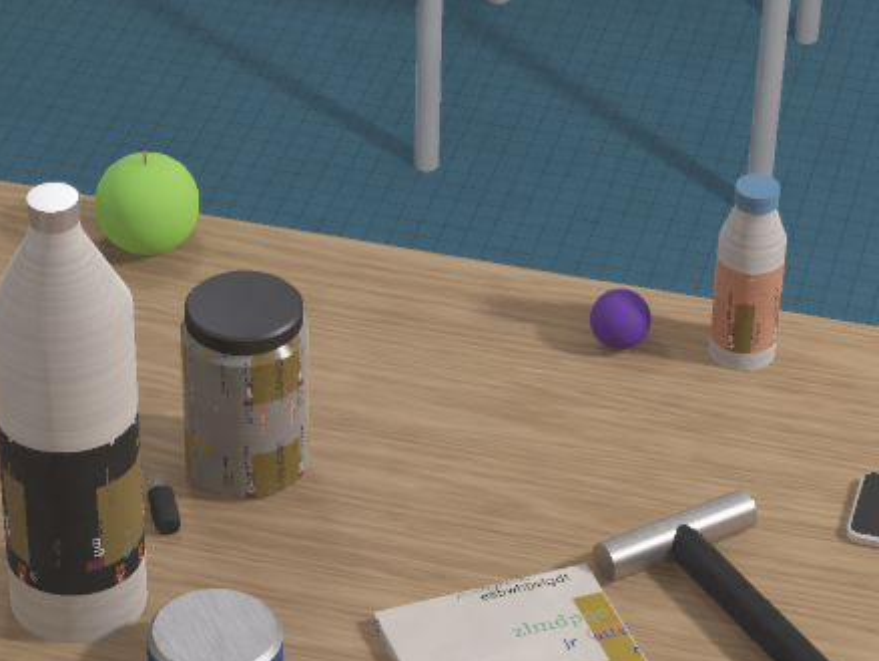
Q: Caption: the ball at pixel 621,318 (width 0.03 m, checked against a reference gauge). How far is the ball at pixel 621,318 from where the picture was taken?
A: 1.7 m.
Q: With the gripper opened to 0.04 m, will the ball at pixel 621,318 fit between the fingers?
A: Yes.
